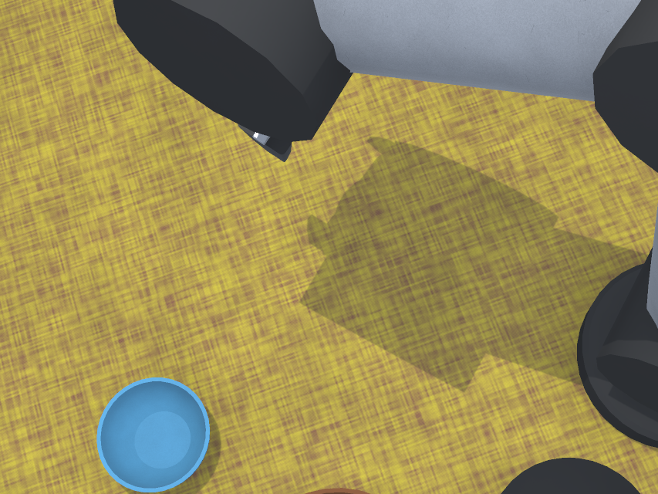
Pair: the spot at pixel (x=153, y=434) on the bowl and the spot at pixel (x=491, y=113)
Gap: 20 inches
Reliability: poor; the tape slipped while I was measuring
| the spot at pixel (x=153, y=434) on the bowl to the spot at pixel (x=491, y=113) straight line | 15 inches |
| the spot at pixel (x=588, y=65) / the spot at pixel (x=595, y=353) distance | 16 inches |
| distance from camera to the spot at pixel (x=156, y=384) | 31 inches |
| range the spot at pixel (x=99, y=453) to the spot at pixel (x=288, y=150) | 11 inches |
